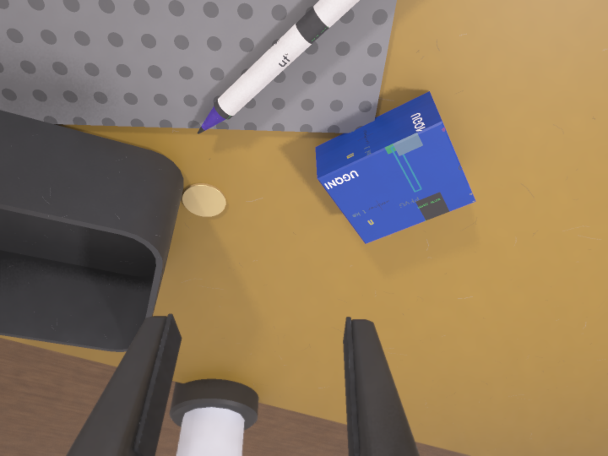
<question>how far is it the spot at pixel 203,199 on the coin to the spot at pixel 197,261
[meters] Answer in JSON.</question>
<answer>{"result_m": 0.061}</answer>
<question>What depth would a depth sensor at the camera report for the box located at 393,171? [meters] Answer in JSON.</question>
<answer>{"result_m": 0.219}</answer>
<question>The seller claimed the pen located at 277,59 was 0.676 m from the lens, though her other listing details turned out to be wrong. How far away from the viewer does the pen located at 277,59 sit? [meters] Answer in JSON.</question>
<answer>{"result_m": 0.193}</answer>
